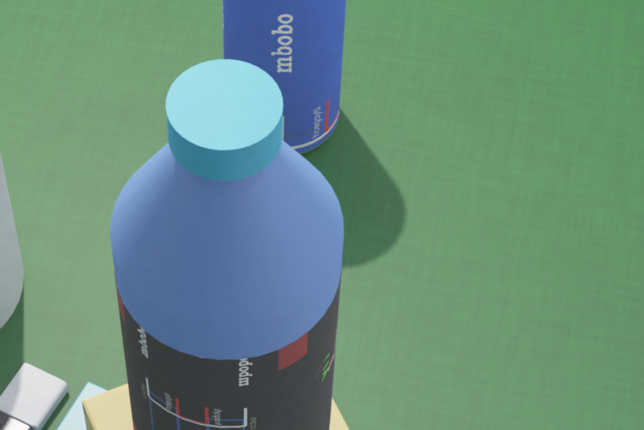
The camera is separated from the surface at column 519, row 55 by 81.6cm.
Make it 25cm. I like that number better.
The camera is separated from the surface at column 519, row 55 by 81.6cm.
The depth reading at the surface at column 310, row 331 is 47.9cm.
